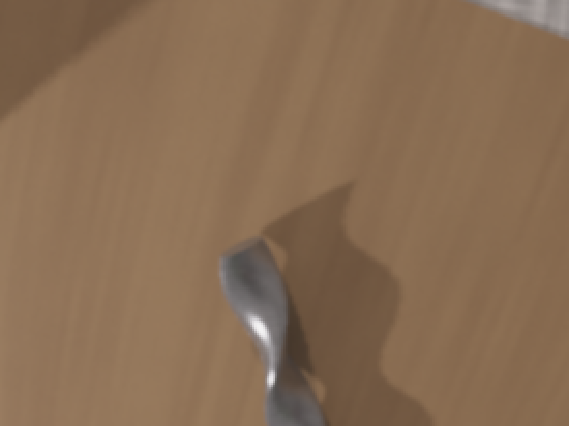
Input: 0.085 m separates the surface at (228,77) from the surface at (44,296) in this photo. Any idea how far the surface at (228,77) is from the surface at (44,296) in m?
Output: 0.085 m
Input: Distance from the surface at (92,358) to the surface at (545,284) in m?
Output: 0.131 m
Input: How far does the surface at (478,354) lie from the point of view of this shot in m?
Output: 0.204 m
